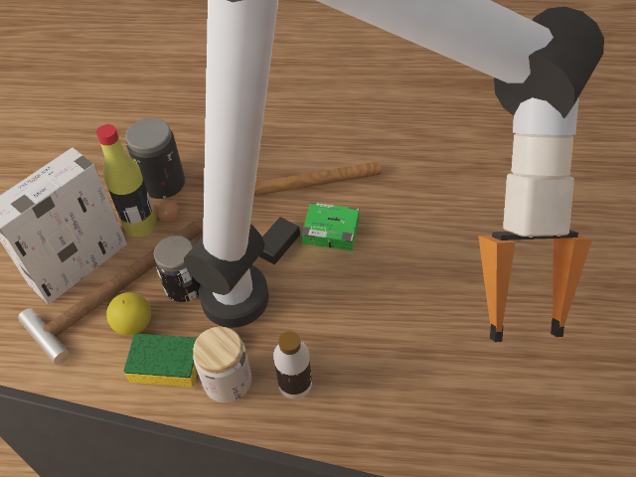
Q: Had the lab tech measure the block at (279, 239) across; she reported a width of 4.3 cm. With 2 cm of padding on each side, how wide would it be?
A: 8.3 cm
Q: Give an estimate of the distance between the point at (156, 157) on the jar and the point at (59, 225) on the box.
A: 19.9 cm
